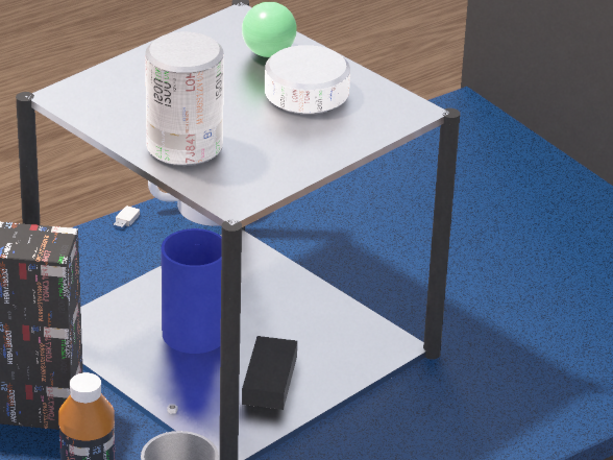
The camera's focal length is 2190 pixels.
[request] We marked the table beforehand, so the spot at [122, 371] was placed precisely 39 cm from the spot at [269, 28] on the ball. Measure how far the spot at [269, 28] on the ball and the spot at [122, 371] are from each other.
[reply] 39 cm
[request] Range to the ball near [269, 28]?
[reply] 221 cm
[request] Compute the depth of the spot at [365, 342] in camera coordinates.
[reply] 234 cm
